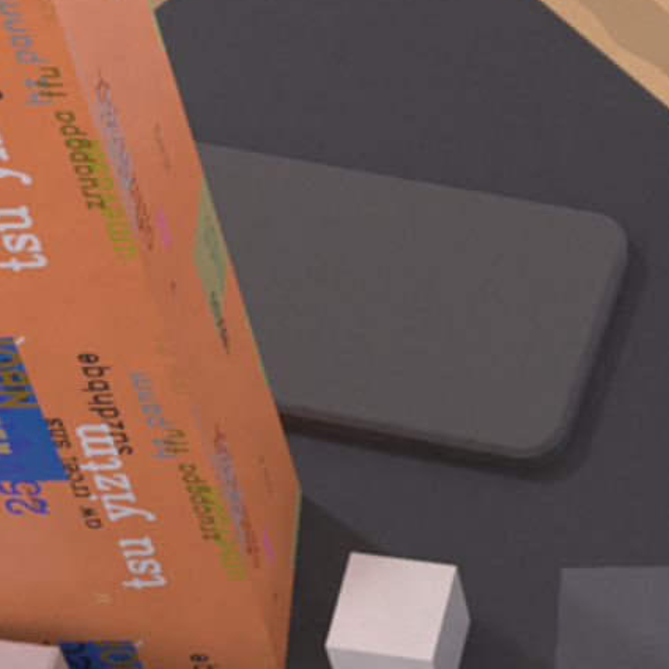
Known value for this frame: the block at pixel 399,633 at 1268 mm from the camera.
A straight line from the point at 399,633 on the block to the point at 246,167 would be 200 mm long.
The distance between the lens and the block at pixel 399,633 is 1268 mm.
